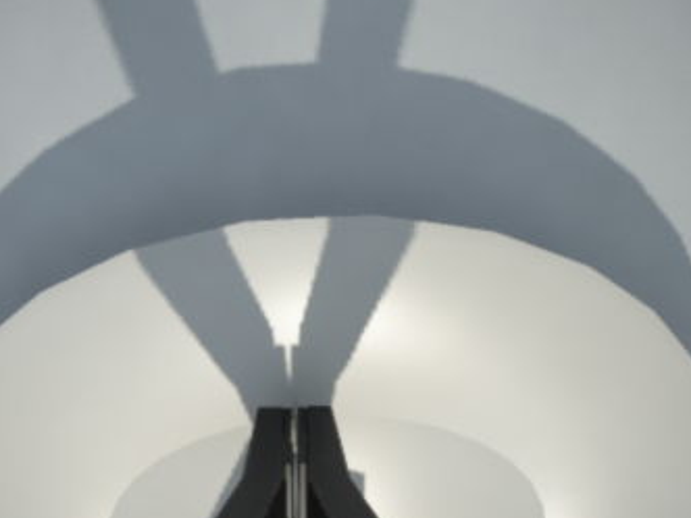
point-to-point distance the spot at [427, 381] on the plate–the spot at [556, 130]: 0.06 metres
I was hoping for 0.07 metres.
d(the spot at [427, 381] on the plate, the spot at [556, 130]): 0.06 metres
